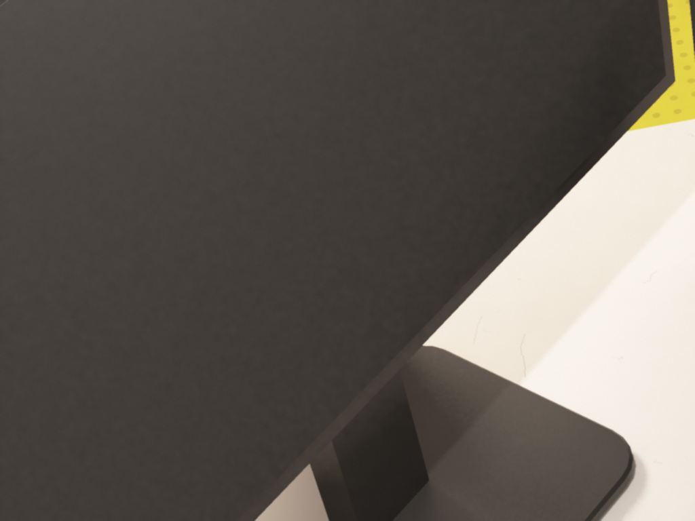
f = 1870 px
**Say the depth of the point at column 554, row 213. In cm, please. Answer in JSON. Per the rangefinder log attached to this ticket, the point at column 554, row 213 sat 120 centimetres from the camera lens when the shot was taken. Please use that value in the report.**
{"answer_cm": 120}

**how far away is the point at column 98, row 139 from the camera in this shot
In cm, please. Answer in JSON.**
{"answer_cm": 73.9}

